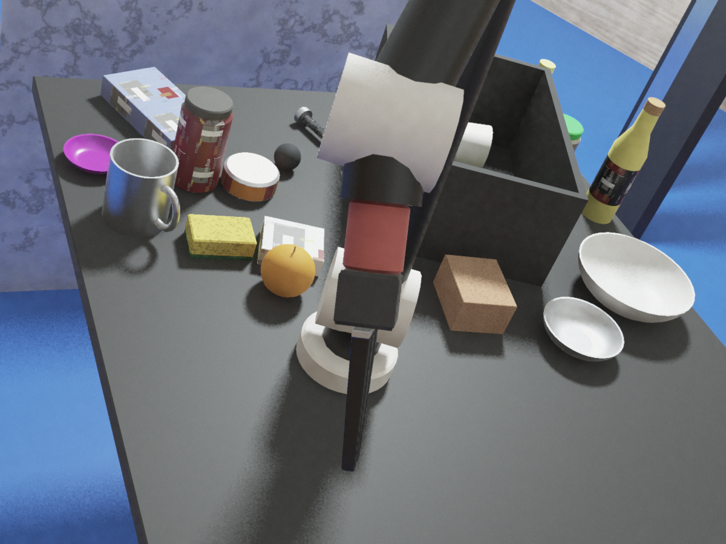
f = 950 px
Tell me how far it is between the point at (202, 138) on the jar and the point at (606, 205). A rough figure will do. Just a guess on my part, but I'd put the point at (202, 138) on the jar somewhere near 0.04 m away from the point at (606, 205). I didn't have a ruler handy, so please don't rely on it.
About 0.72 m.
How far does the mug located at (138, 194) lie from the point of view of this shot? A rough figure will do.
About 1.24 m.
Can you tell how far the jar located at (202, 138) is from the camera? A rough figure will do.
About 1.33 m.
